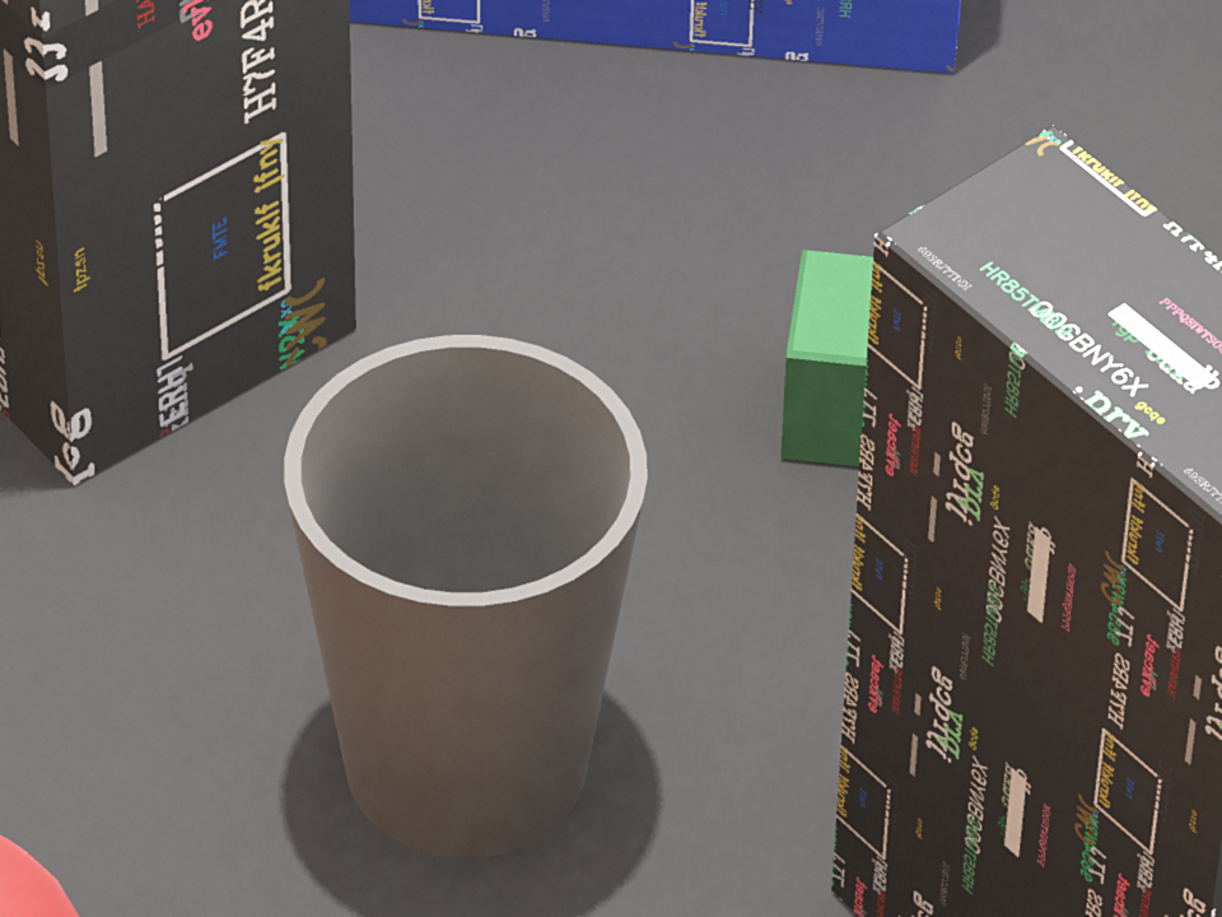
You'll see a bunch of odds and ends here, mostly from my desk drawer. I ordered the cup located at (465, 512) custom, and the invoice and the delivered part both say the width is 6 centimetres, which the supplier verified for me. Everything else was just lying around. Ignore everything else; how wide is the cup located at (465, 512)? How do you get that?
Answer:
Actual size = 6.0 cm (your figure)
No estimate is needed, so the answer is 6.0 cm.
